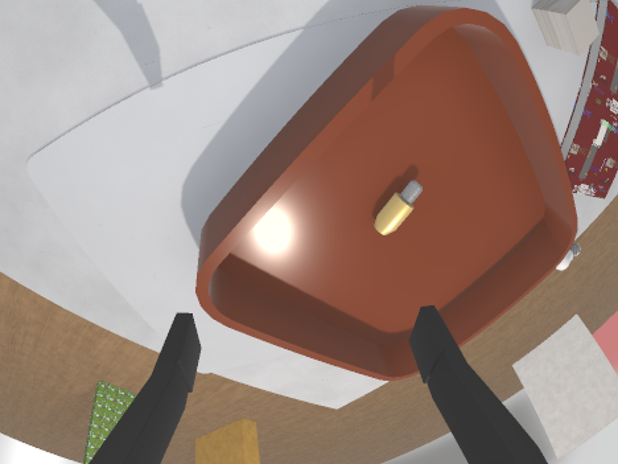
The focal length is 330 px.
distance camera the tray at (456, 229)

9.5 in

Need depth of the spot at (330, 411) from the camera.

83.1 in

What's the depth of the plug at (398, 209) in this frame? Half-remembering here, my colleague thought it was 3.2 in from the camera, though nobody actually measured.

7.9 in

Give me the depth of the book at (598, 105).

7.3 in

